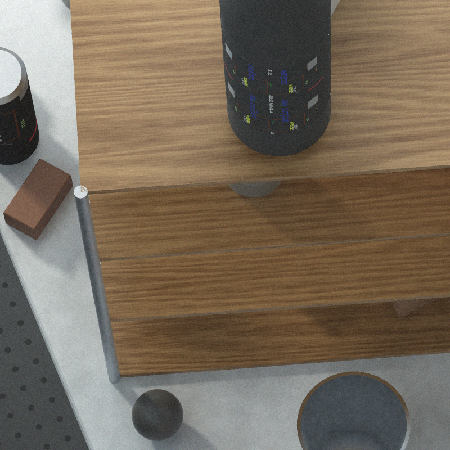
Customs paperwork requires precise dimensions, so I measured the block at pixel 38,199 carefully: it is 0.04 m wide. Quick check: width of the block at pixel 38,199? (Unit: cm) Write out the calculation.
True span = 4.0 cm (from the question)
There's nothing to calculate: the width is 4.0 cm.
